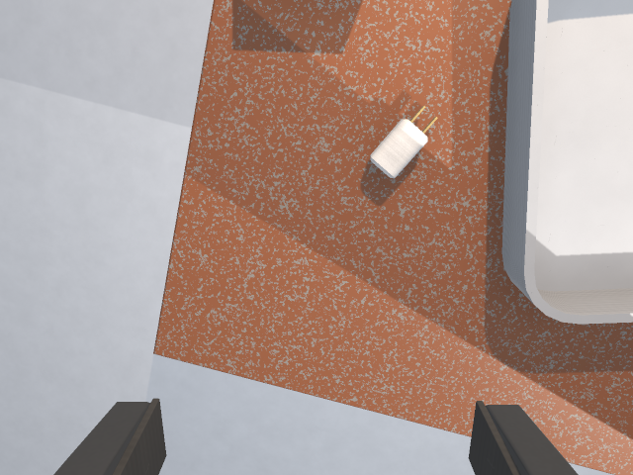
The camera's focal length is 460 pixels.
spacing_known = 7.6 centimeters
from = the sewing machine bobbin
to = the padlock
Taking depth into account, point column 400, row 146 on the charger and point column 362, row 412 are 128.3 centimeters apart.
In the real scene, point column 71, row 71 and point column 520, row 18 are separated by 126.8 centimeters, point to point.
